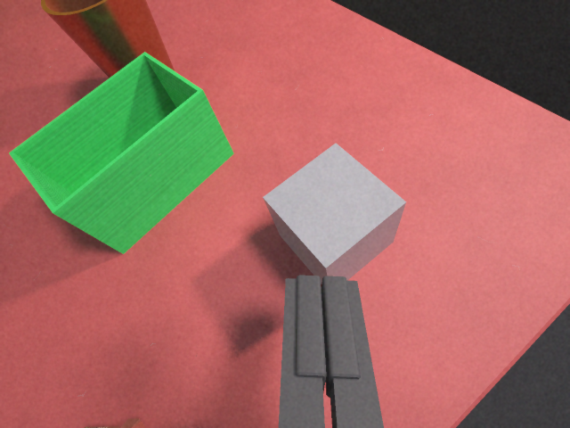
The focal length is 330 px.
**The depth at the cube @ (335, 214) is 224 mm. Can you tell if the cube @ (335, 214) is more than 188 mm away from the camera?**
Yes

